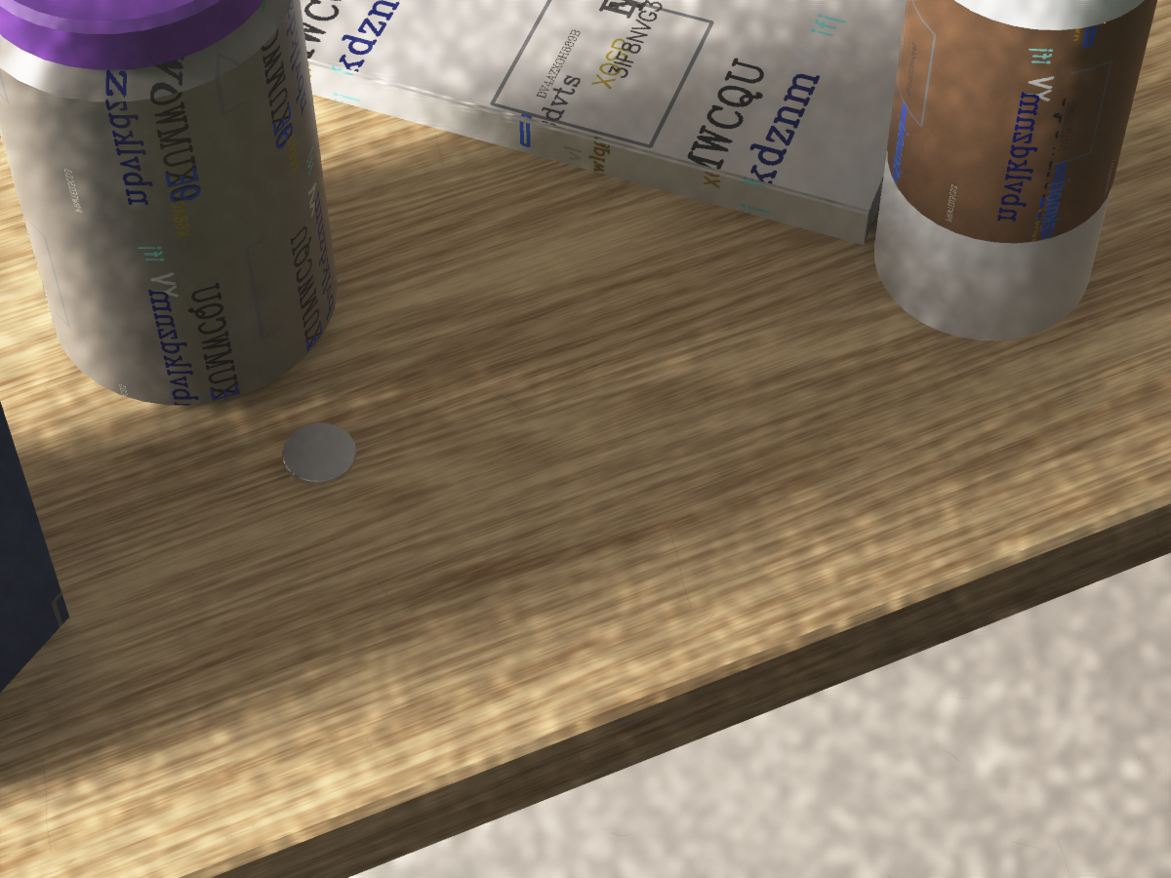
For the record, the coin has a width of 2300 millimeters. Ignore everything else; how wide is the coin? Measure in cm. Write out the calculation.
2300 millimeters can't be right, so I'll go by the picture.
Distance from the camera ≈ 64.4 cm
Endpoints: (282, 454), (355, 454)
Span in the image = 355 - 282 = 73 px
Focal length ≈ 2460 px
True span = distance from the camera * span in the image / focal length = 64.4 * 73 / 2460 = 1.9 cm
